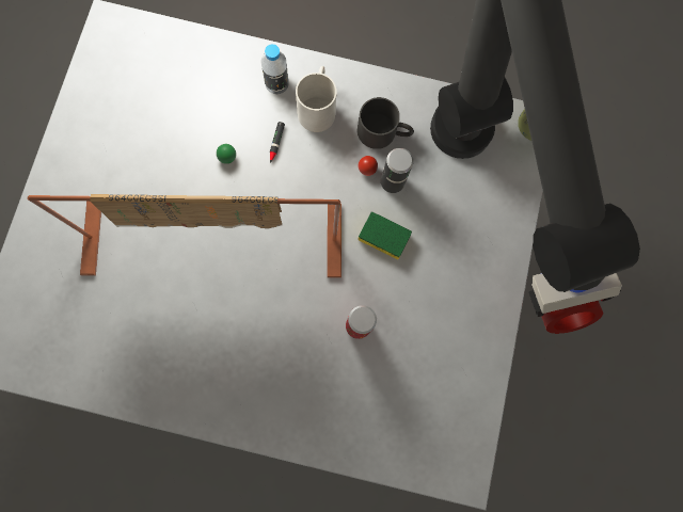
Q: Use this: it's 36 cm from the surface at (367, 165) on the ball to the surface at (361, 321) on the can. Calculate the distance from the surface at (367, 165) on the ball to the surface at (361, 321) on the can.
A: 36 cm
